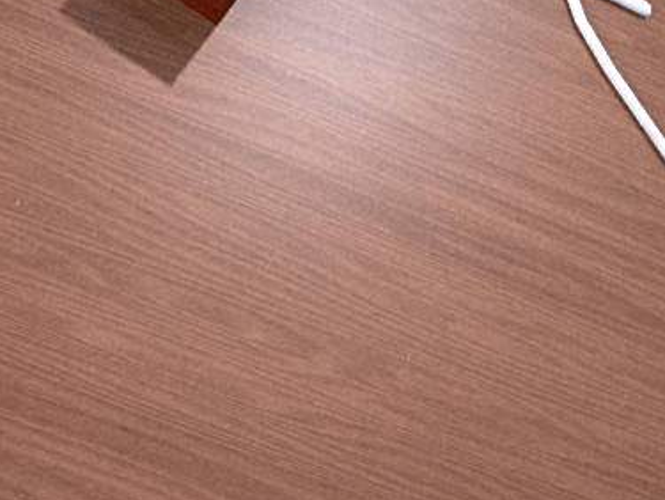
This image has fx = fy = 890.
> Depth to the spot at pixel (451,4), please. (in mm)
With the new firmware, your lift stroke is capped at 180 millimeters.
about 440 millimeters
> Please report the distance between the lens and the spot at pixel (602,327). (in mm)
about 421 millimeters
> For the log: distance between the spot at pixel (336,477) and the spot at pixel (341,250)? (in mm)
about 95 millimeters
